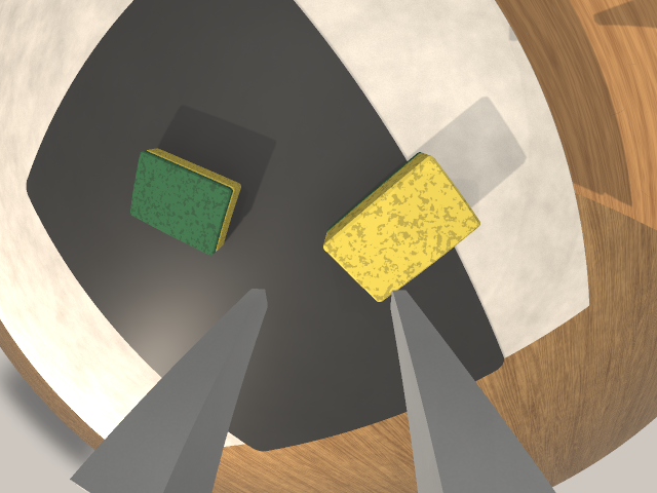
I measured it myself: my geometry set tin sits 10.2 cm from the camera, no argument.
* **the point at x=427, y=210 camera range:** 18.8 cm
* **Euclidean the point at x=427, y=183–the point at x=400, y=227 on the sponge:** 3.5 cm
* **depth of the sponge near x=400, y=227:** 19.4 cm
